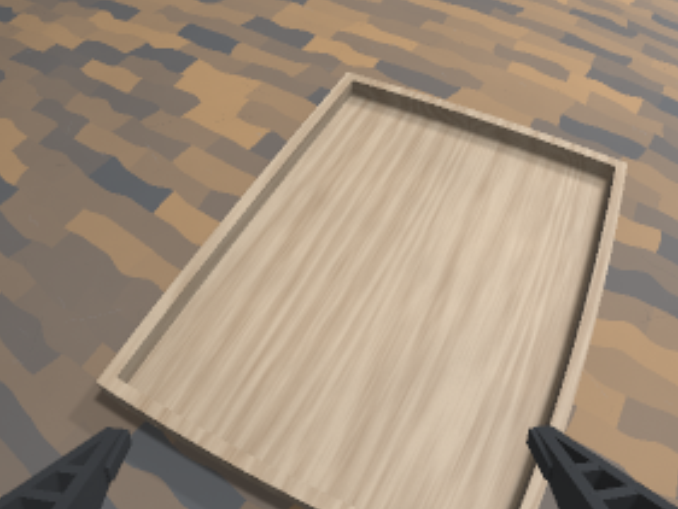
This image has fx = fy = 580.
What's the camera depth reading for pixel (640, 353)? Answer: 19.8 centimeters.
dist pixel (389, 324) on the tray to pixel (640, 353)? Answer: 9.7 centimeters.
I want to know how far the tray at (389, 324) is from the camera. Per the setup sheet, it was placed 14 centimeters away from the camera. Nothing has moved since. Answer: 14 centimeters.
